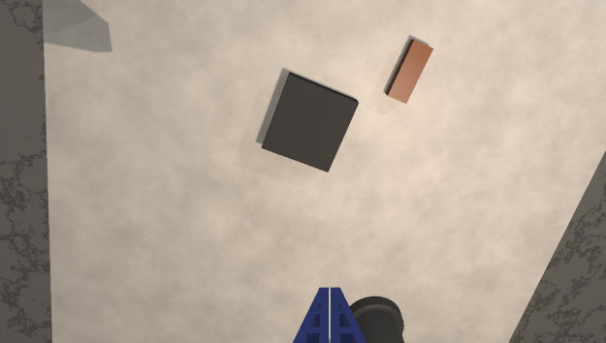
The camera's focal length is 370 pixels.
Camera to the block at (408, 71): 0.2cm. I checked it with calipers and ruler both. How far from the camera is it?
About 40.2cm, going by the photo. Is 0.2cm a typo?
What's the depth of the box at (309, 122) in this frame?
42cm
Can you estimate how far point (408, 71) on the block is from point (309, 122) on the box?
12.6cm
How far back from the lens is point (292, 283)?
53.2cm
